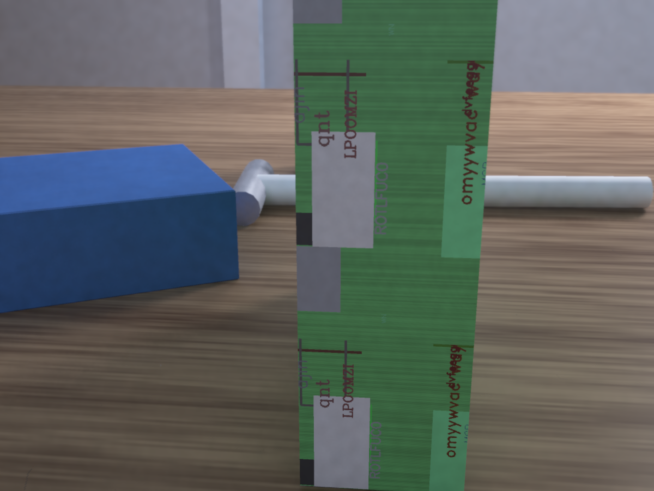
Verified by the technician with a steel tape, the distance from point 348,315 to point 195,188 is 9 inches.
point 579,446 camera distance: 12 inches.
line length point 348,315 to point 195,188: 9 inches.
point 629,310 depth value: 17 inches.
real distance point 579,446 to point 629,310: 6 inches.
